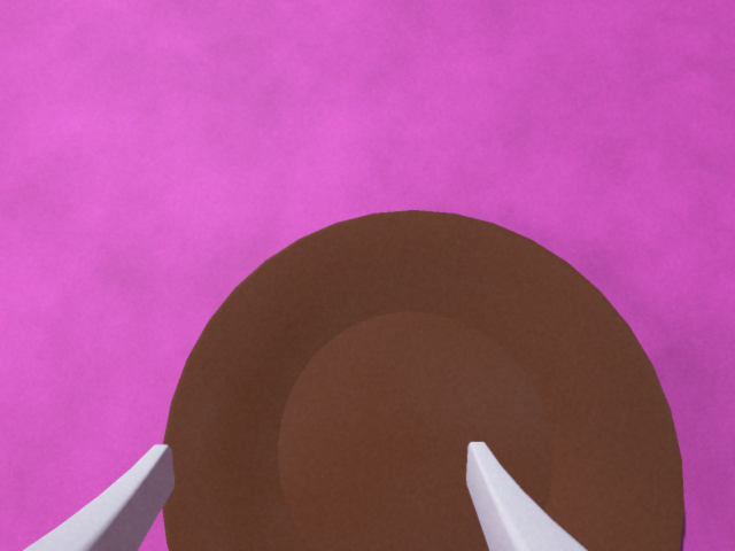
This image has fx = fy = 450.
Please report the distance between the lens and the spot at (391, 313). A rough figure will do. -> The camera is 9 inches from the spot at (391, 313).
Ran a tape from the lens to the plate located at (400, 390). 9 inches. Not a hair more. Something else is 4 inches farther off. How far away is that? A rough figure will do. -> Going by the figure you gave, it's 13 inches.
